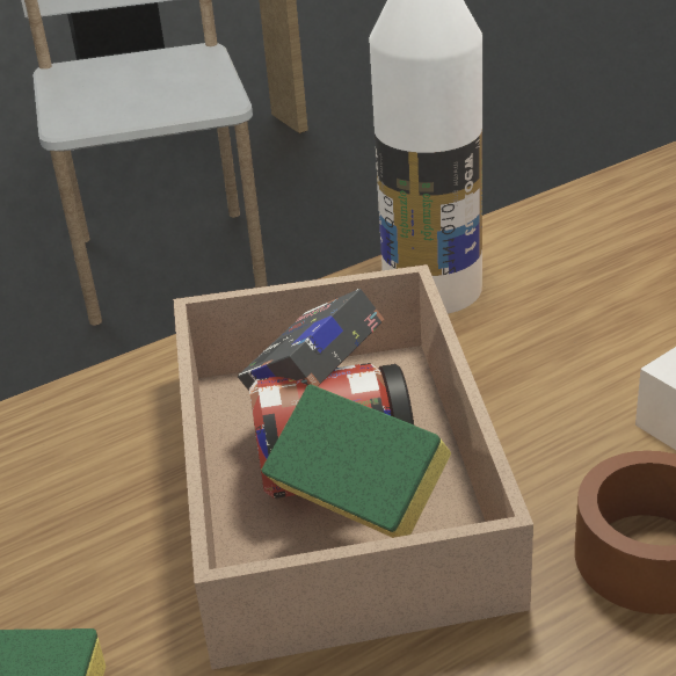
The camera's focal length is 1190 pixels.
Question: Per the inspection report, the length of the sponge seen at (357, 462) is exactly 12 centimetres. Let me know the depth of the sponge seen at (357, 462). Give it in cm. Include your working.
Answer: Actual span = 12.0 cm (given)
Opposite edges: (284, 427), (430, 493)
Span in pixels = sqrt((430 - 284)**2 + (493 - 427)**2) = 160 px
Depth = focal length * actual span / span in pixels = 1190 * 12.0 / 160 = 89.2 cm
